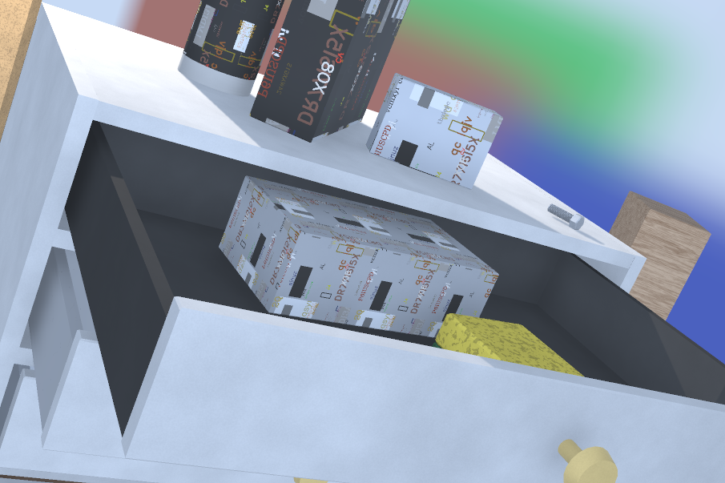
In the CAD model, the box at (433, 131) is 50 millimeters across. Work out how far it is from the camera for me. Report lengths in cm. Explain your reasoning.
True size = 5.0 cm (as stated)
Edges: (419, 171), (448, 94)
Size in pixels = sqrt((448 - 419)^2 + (171 - 94)^2) = 82 px
Focal length: about 920 px
Distance = focal length * true size / size in pixels = 920 * 5.0 / 82 = 56.1 cm
